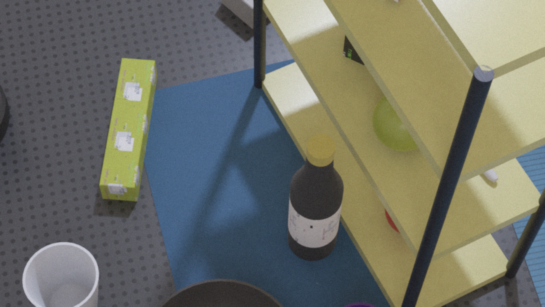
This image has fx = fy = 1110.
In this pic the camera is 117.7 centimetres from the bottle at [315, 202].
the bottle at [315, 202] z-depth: 117.7 centimetres
